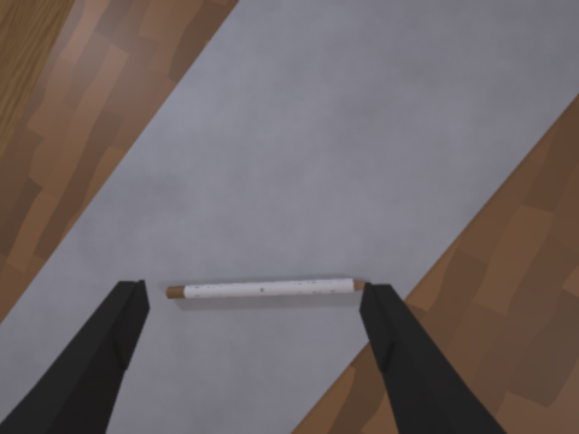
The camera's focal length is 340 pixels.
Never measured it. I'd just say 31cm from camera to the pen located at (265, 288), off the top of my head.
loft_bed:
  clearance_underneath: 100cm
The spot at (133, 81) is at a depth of 27cm.
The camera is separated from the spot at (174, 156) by 26cm.
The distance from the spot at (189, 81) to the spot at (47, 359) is 25cm.
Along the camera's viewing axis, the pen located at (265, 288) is 23cm out.
